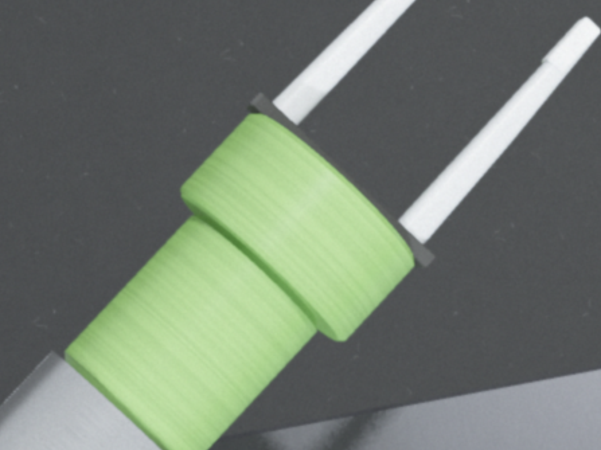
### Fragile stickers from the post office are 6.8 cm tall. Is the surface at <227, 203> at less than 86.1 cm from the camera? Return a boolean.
false

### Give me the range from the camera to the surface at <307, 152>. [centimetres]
Close to 104.9 cm.

